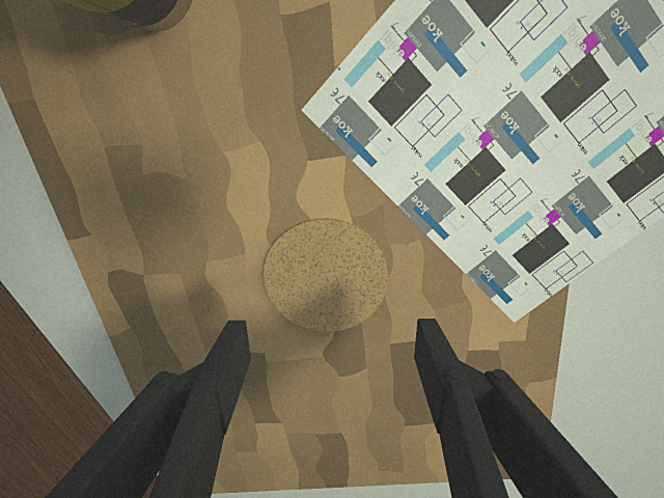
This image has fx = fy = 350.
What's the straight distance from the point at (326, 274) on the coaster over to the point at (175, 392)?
13.8 centimeters.
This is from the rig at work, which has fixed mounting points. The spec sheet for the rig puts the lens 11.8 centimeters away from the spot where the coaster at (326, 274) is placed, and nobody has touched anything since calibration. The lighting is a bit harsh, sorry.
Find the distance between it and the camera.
11.8 centimeters.
